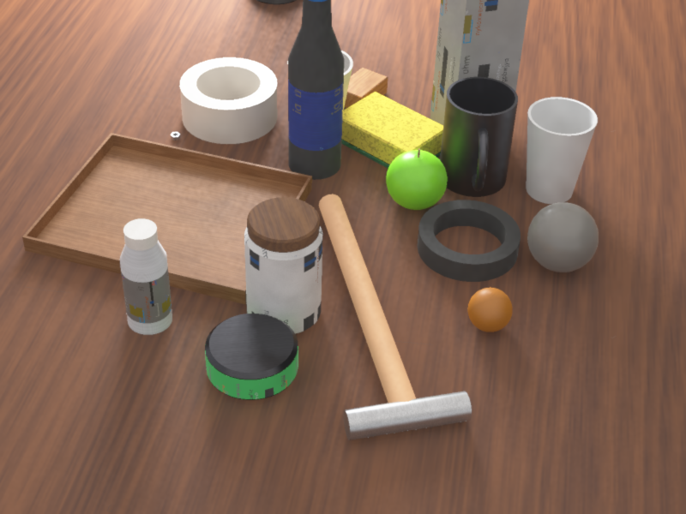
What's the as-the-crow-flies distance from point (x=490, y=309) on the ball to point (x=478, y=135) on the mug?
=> 9 in
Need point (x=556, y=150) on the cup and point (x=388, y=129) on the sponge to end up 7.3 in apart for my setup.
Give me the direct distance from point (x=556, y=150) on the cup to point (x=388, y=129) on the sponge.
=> 7.9 in
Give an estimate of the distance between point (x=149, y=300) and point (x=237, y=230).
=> 6.9 in
